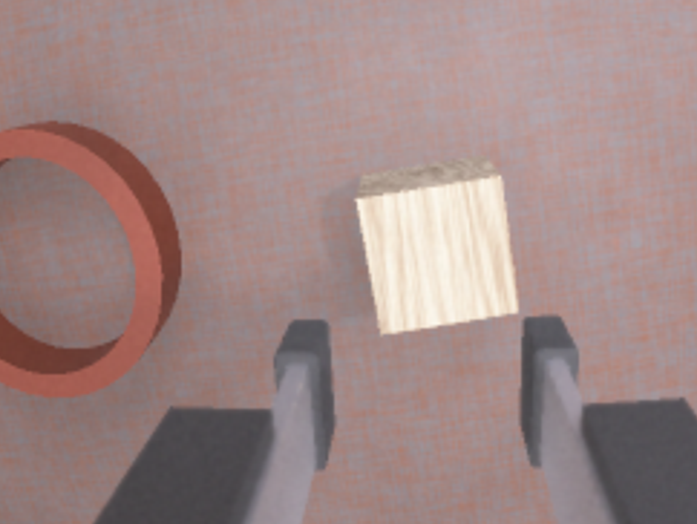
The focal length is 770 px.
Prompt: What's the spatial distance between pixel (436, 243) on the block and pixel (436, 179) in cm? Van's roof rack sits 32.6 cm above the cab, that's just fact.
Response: 1.9 cm

